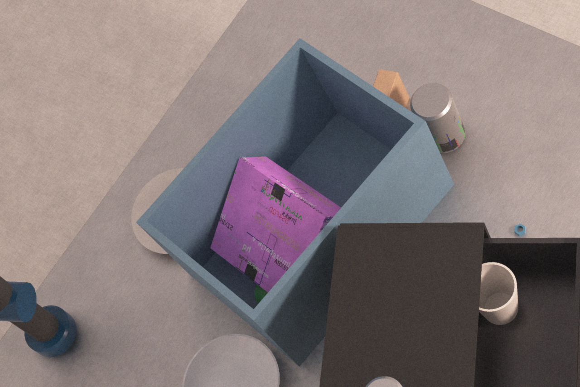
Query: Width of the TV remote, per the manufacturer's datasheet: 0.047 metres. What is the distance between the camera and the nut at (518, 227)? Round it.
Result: 2 metres
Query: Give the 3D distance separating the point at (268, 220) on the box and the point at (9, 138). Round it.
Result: 1.4 metres
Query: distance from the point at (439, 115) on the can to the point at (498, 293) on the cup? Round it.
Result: 0.3 metres
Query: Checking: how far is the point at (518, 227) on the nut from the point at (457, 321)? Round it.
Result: 0.3 metres
